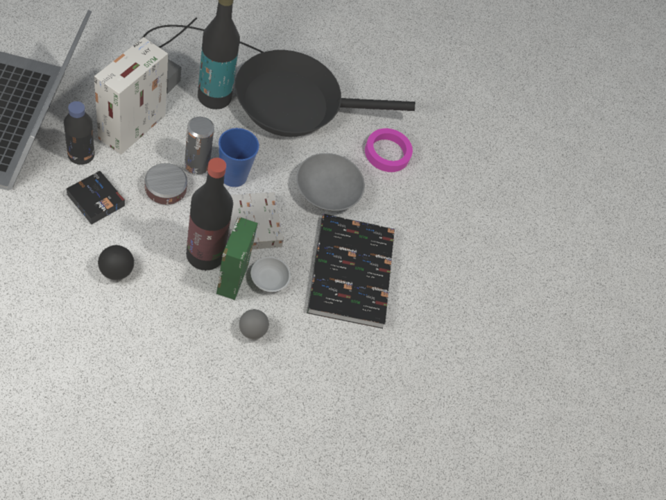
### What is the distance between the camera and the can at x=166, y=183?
168 cm

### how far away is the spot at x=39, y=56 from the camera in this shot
182 cm

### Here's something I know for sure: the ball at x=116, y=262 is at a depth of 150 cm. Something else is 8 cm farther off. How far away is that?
158 cm

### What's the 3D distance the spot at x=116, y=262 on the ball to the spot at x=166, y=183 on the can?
21 cm

